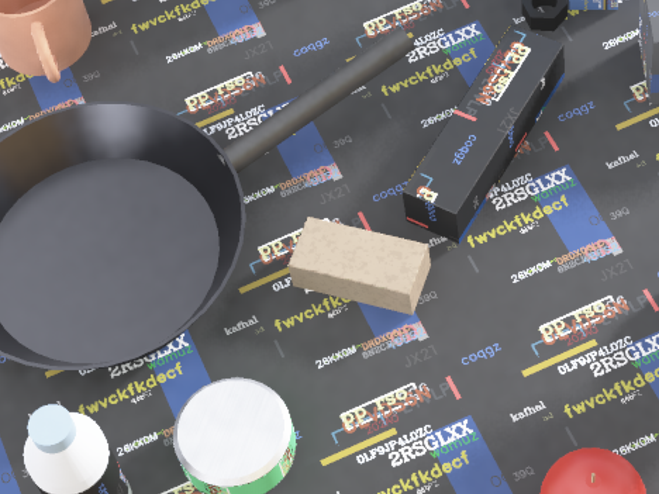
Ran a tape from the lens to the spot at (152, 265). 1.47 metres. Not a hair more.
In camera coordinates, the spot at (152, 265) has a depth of 1.47 metres.
